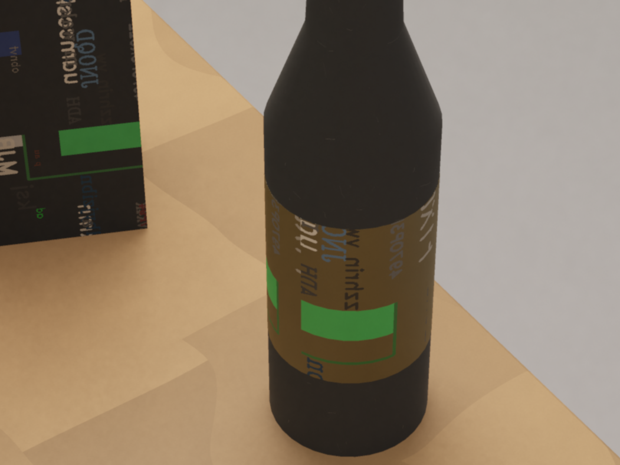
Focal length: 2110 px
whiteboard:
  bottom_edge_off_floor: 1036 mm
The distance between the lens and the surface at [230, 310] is 835 mm.
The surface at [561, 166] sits 1904 mm from the camera.
